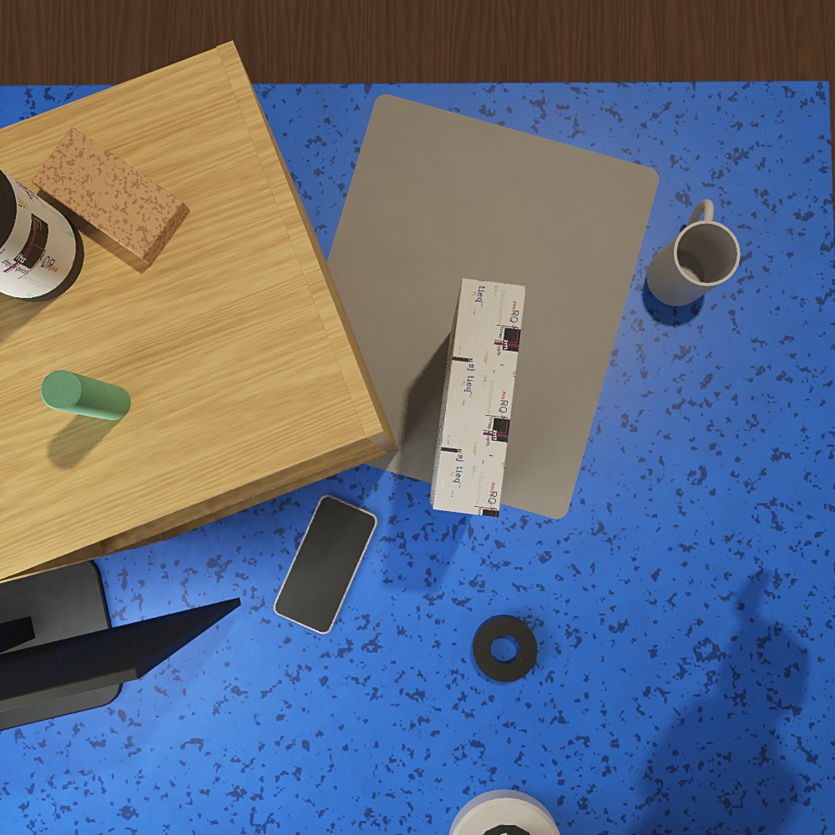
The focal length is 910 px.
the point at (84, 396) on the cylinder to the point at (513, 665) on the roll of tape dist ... 636 millimetres
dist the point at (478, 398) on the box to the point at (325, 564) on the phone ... 353 millimetres
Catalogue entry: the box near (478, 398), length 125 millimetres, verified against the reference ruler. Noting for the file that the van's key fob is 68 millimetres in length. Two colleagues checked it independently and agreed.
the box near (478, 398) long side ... 125 millimetres
